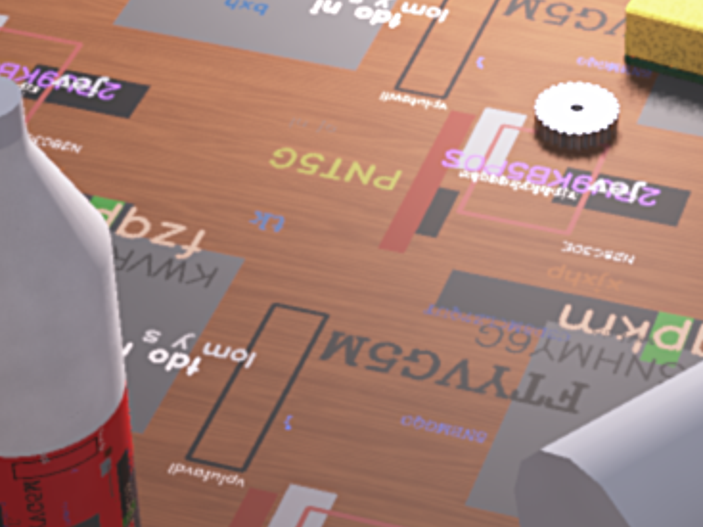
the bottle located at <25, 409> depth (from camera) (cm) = 121
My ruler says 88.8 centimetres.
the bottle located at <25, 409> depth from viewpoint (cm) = 88.8
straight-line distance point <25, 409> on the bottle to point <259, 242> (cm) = 28
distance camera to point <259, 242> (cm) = 115.6
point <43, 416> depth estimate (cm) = 89.2
